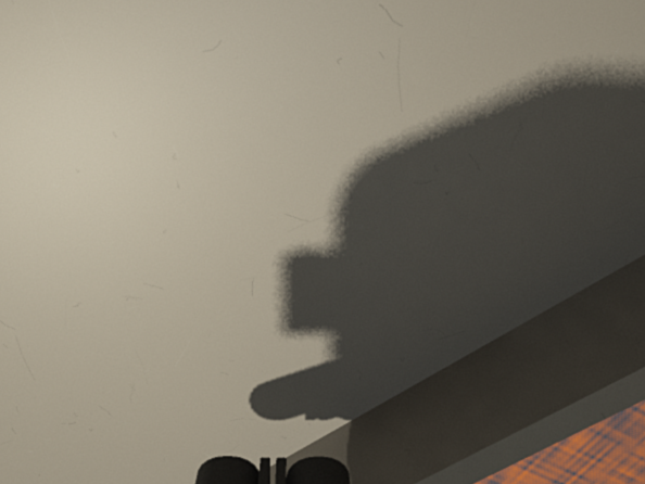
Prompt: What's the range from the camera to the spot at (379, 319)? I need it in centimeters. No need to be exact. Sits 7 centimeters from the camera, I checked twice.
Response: 7 centimeters.

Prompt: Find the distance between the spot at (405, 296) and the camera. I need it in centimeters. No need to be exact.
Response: 7 centimeters.

